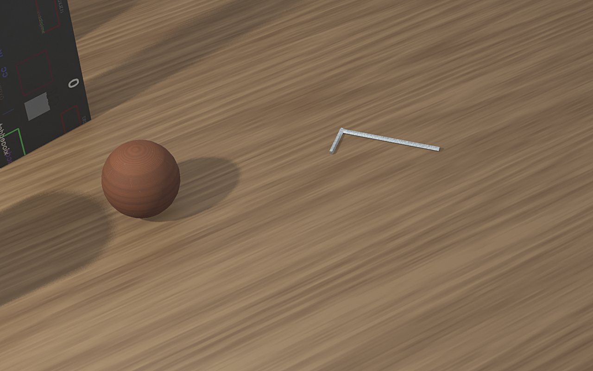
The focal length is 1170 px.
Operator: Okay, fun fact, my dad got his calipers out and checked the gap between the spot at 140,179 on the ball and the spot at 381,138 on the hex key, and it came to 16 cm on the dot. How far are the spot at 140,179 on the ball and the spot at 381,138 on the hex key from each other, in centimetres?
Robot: 16 centimetres
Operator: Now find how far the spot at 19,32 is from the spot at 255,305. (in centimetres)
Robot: 21.4 centimetres
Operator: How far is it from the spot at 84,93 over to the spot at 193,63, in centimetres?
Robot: 9 centimetres
